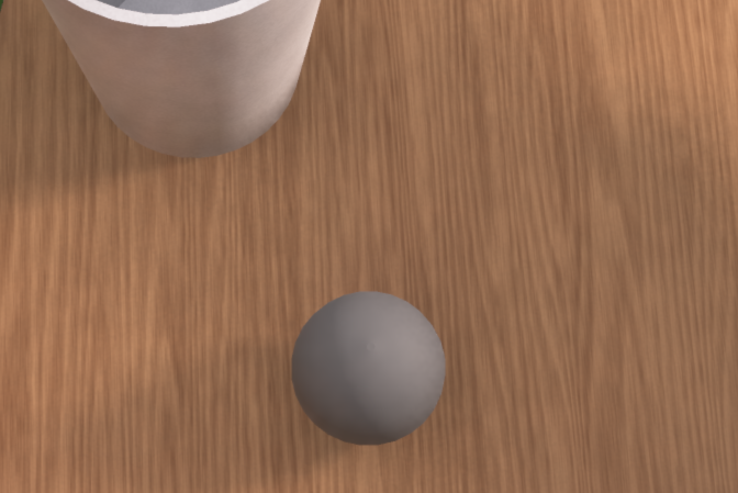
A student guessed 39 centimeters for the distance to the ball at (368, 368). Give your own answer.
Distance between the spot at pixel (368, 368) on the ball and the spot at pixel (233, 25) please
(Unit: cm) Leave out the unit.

9.5

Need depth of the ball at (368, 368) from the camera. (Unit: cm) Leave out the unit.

49.1

